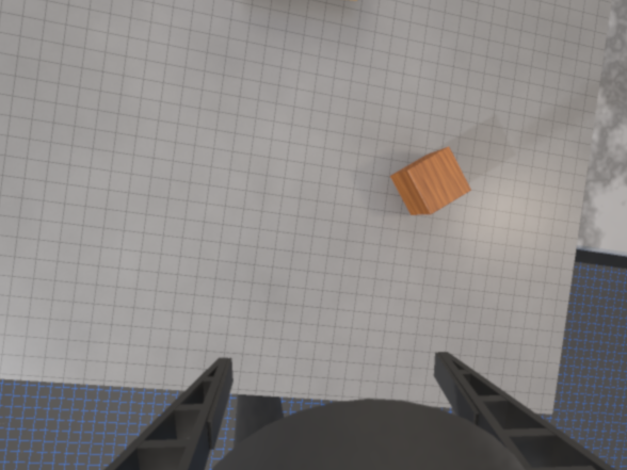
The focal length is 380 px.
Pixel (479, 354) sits 26.9 cm from the camera.
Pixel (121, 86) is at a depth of 22.4 cm.
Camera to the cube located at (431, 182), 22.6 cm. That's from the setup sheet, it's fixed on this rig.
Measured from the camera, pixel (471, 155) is 26.1 cm away.
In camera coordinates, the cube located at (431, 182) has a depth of 22.6 cm.
